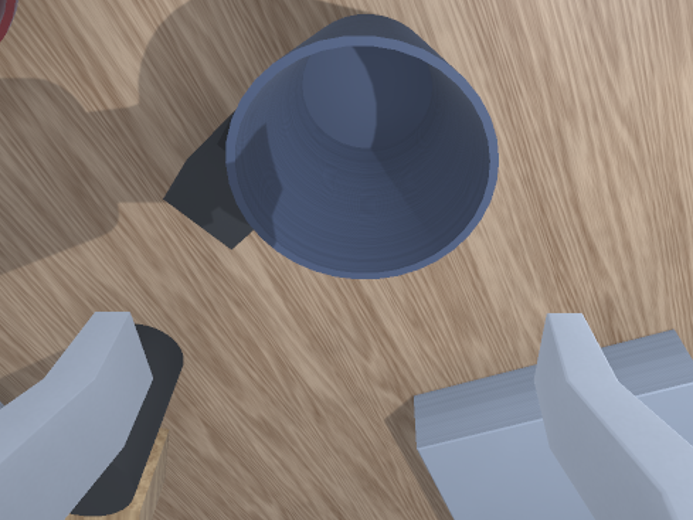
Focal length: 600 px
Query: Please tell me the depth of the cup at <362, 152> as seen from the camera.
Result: about 278 mm
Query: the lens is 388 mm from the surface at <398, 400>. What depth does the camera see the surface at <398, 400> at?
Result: 388 mm
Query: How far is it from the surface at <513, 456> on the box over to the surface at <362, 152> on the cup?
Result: about 203 mm
